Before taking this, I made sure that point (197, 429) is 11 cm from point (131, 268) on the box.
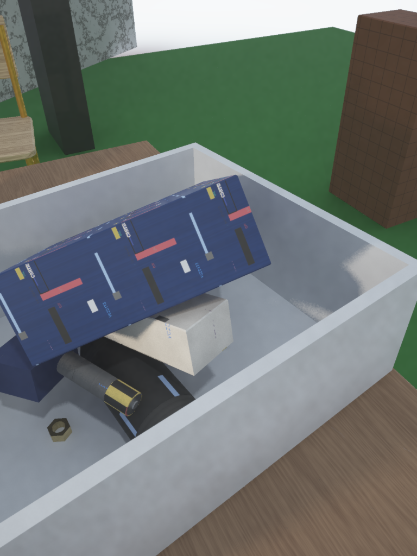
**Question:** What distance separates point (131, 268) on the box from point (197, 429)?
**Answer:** 11 cm

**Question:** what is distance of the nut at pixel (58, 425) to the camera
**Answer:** 38.6 cm

